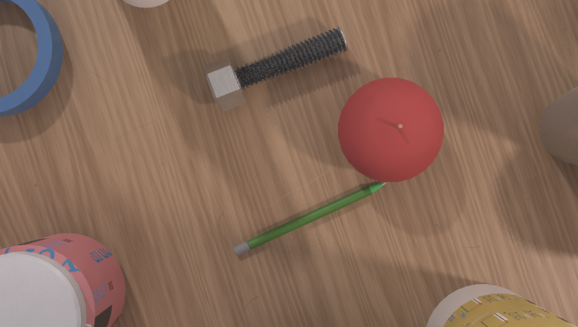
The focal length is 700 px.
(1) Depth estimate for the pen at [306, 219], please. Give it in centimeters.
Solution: Approx. 51.6 cm
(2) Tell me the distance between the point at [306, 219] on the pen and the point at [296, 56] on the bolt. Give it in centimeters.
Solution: Approx. 11.8 cm
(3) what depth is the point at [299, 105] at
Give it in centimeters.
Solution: Approx. 52.4 cm
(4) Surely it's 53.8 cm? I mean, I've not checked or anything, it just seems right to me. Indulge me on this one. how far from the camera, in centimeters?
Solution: Approx. 52.4 cm
